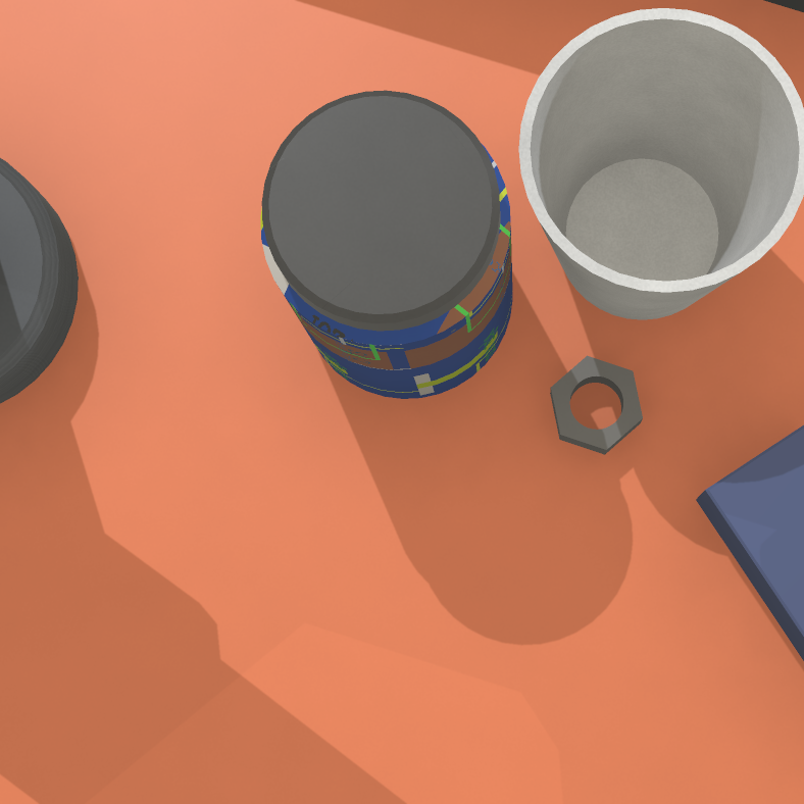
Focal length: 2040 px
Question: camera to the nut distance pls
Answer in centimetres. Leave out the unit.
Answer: 62.4

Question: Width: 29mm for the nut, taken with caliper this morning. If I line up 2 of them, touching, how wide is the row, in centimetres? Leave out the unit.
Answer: 5.8

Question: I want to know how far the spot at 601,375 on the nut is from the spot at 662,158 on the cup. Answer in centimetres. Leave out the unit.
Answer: 7.2

